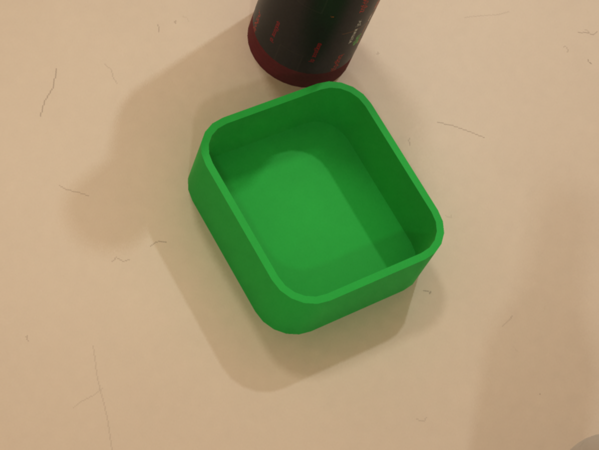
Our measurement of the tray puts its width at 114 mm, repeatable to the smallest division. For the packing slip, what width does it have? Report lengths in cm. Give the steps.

True size ≈ 11.4 cm (given)
No estimate is needed, so the answer is 11.4 cm.
